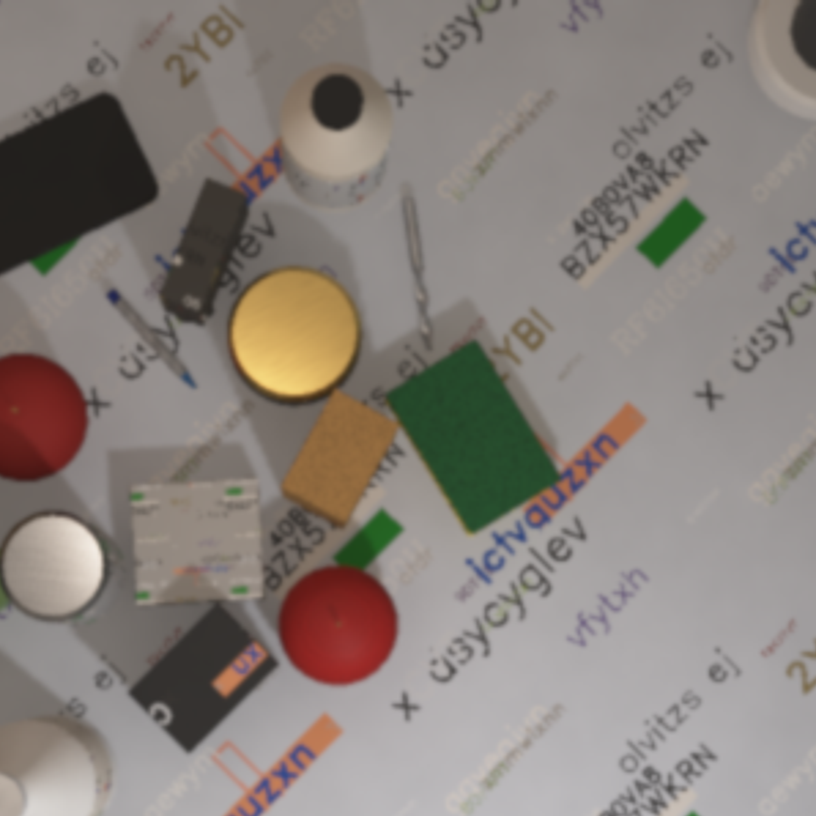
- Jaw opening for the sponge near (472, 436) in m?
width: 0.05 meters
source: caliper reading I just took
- 0.05 m
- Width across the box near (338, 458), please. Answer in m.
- 0.03 m
